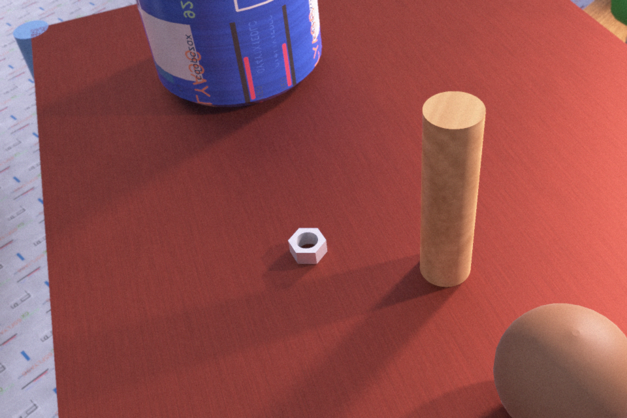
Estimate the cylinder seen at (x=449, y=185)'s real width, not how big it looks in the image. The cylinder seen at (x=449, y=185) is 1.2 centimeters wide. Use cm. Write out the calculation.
True span ≈ 1.2 cm (given)
No estimate is needed, so the answer is 1.2 cm.
